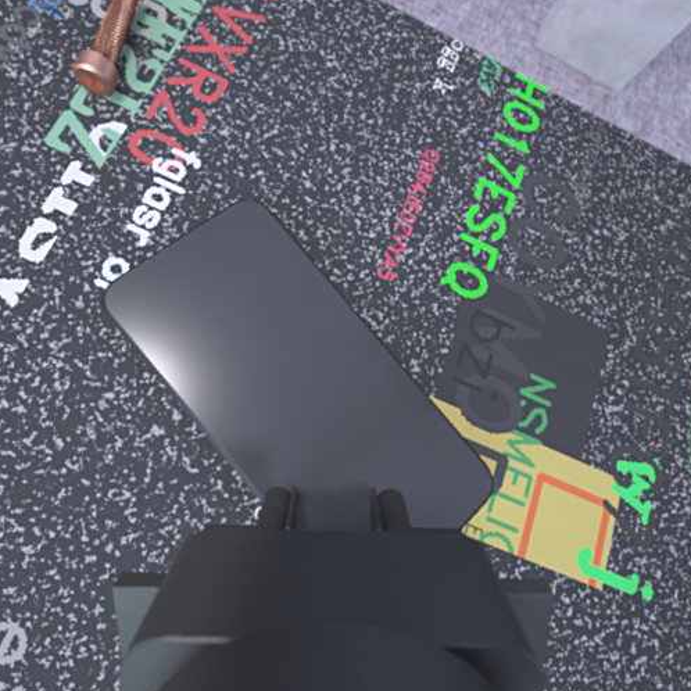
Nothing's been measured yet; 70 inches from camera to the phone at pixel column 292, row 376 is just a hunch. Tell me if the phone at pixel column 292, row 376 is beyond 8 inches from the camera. No
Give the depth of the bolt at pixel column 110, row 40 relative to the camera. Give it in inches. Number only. 7.5
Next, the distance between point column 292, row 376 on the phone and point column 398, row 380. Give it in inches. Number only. 1.7
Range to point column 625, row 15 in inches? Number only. 47.1
